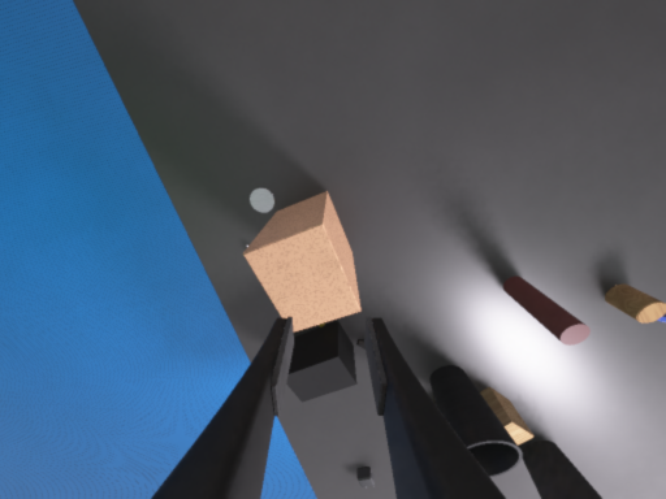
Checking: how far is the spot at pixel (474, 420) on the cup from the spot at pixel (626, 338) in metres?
0.232
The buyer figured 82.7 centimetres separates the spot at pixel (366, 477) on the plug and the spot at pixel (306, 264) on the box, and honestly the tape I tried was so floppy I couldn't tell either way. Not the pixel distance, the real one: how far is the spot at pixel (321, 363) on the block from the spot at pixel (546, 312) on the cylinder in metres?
0.213
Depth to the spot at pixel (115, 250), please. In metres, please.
1.1
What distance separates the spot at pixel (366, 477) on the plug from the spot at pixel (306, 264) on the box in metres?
0.463
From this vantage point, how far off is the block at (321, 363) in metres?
0.246
